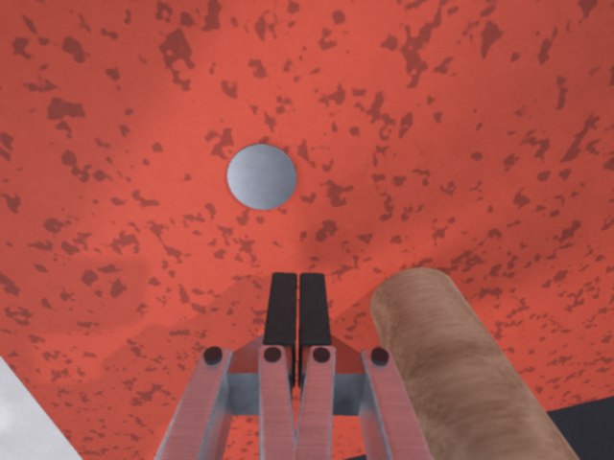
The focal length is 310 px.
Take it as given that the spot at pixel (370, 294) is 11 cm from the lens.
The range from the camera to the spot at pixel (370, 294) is 11 cm.
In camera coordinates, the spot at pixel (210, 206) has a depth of 9 cm.
